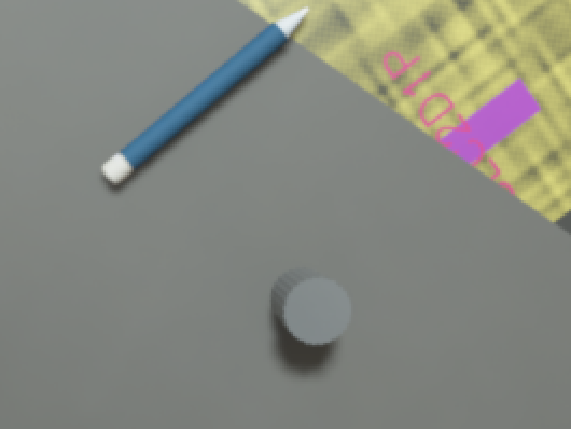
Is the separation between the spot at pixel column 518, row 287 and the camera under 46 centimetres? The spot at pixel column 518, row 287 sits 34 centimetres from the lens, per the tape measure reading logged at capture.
yes
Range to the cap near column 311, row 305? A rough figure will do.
29 centimetres
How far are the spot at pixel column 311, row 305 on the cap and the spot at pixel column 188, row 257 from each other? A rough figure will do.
6 centimetres
